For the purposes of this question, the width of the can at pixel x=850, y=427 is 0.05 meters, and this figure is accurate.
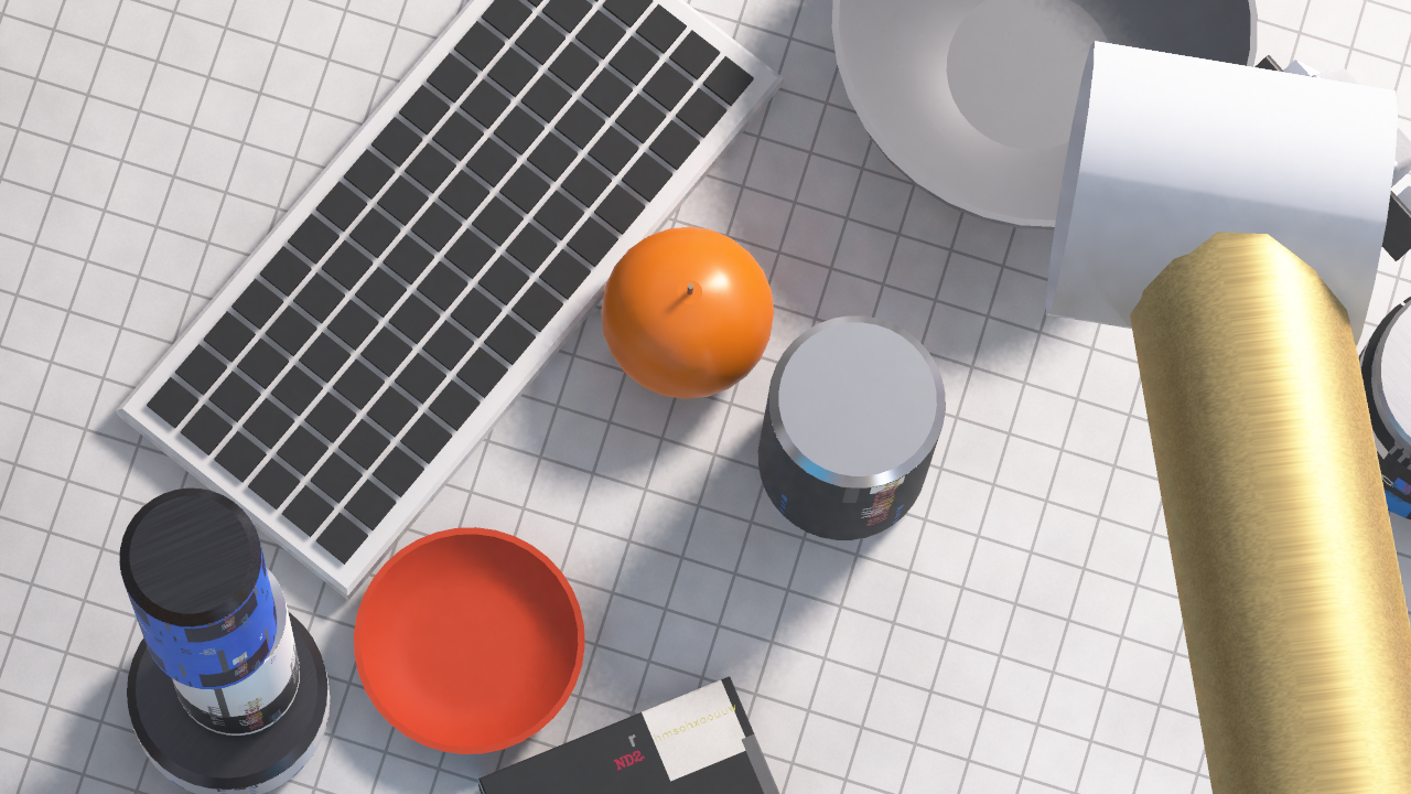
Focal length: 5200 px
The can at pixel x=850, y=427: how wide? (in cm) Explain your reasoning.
Physical size ≈ 5.0 cm (given)
So the width is 5.0 cm.
